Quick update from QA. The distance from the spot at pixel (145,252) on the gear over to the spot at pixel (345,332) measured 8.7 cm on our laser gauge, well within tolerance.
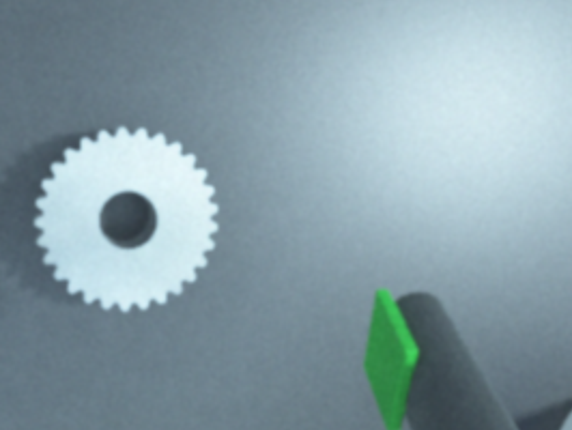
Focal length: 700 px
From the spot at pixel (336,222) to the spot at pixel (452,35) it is 8.1 cm.
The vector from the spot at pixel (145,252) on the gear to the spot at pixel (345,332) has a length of 8.7 cm.
